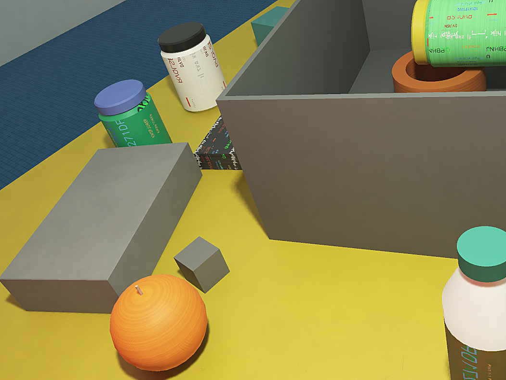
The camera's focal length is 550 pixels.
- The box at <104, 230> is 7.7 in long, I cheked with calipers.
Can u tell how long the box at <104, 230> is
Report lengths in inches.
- 7.7 in.
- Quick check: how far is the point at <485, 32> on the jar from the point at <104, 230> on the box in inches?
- ~14.8 in.
